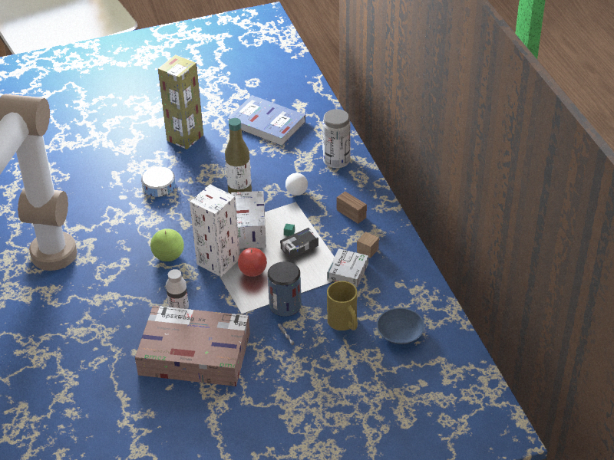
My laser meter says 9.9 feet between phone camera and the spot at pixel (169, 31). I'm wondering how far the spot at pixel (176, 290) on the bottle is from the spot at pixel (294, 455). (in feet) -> around 1.3 feet
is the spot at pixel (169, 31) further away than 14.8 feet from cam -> no
